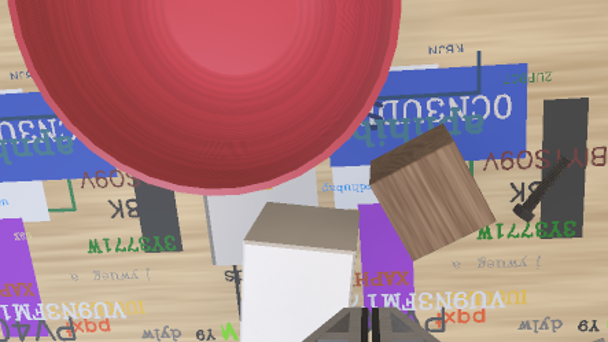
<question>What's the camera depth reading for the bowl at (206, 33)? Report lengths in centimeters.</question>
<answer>24.2</answer>
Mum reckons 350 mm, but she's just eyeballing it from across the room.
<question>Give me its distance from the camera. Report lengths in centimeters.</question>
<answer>24.2</answer>
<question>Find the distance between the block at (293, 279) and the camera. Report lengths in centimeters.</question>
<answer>22</answer>
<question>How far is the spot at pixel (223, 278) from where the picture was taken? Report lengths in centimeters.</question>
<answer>28</answer>
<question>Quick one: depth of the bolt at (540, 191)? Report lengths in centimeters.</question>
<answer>23.8</answer>
